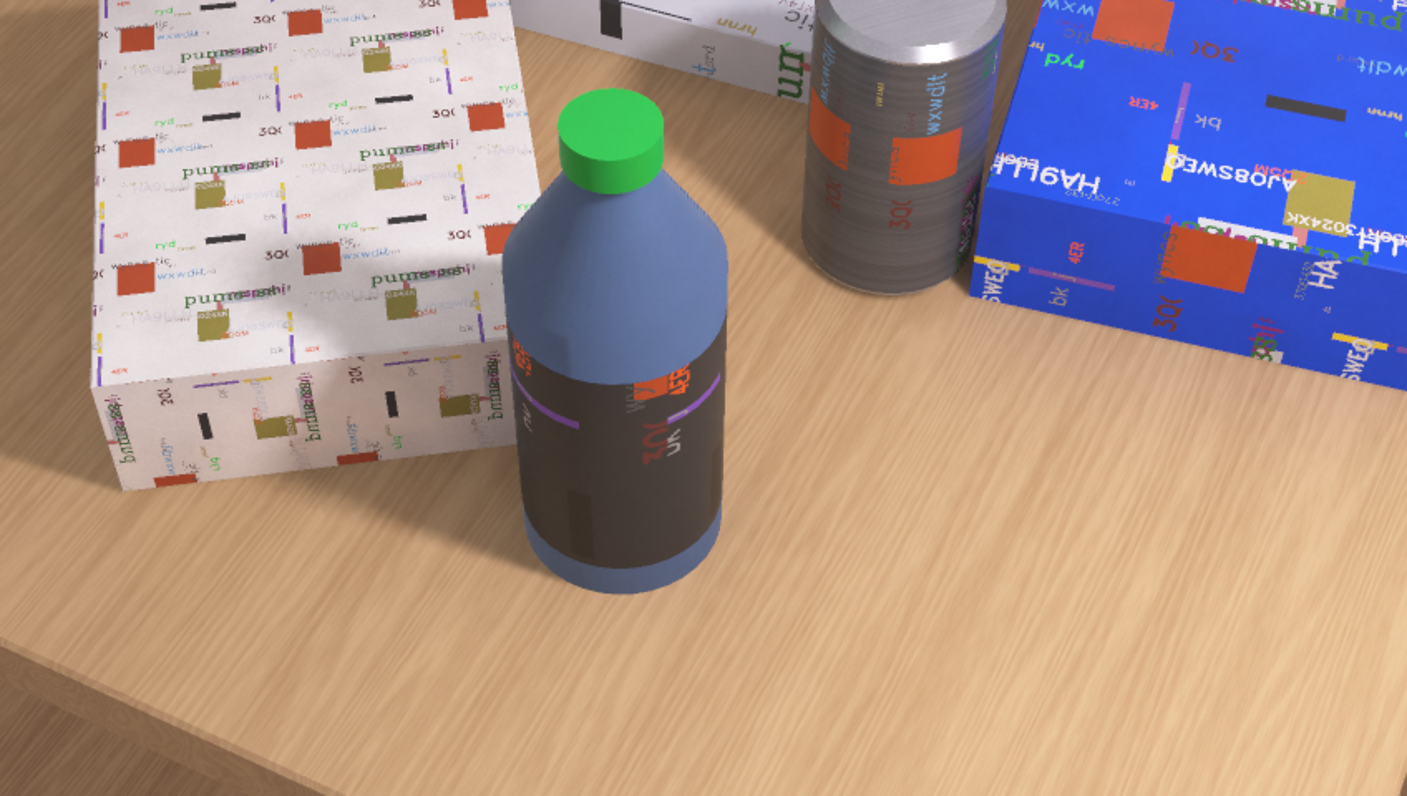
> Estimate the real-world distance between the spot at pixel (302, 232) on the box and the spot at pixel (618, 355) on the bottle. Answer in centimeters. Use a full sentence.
The vector from the spot at pixel (302, 232) on the box to the spot at pixel (618, 355) on the bottle has a length of 17.3cm.
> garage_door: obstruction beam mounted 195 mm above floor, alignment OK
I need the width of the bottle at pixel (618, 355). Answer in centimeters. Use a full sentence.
The bottle at pixel (618, 355) has a width of 6.6cm.
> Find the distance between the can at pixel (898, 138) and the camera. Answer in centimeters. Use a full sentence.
The can at pixel (898, 138) has a depth from the camera of 76.1cm.
